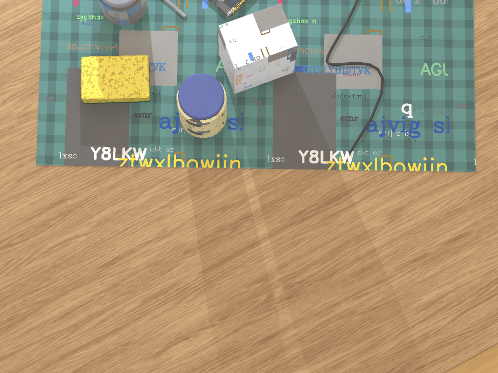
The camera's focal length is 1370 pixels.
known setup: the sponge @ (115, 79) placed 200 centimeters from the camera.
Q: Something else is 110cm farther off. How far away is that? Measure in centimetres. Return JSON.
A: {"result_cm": 310}
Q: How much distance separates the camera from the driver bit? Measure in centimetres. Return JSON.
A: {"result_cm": 205}
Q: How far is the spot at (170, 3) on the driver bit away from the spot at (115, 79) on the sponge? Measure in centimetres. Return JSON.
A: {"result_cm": 15}
